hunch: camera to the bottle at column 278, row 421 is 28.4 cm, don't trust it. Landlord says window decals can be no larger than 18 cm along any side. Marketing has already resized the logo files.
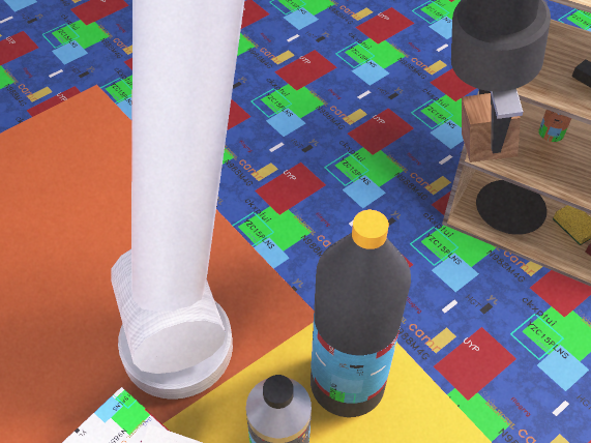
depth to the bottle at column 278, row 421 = 73.7 cm
